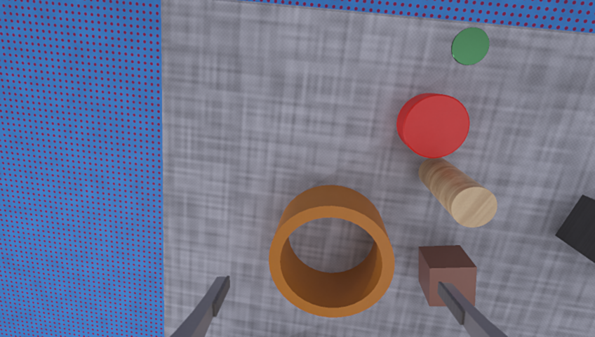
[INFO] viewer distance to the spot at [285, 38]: 25 centimetres
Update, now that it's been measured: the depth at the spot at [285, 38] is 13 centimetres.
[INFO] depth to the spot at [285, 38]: 13 centimetres
